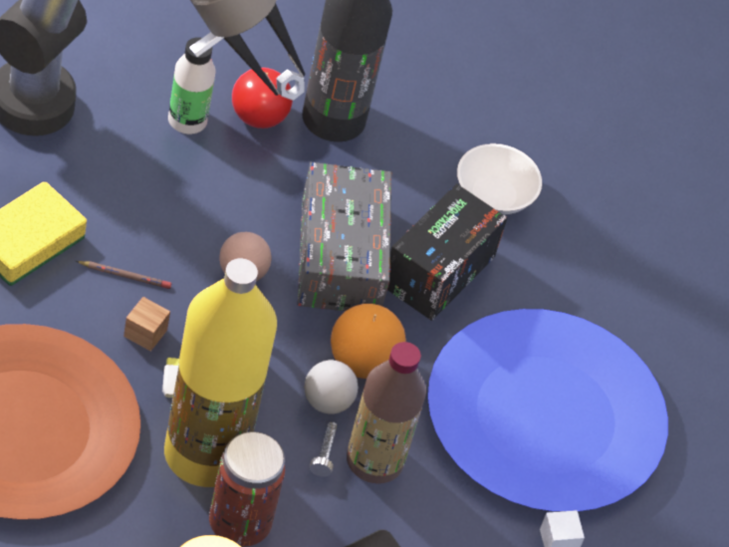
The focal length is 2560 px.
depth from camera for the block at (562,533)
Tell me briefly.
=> 264 cm.
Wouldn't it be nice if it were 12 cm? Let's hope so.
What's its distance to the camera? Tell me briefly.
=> The depth is 264 cm.
